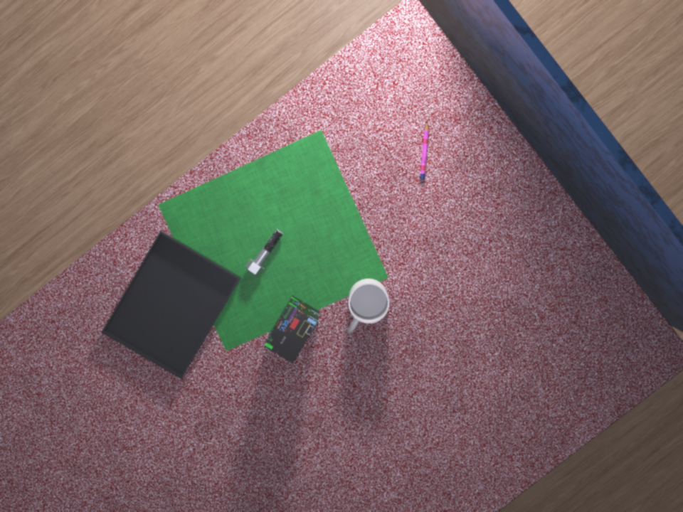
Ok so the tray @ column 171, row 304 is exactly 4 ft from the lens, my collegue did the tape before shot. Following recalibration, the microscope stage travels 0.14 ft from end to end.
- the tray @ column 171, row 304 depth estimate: 4 ft
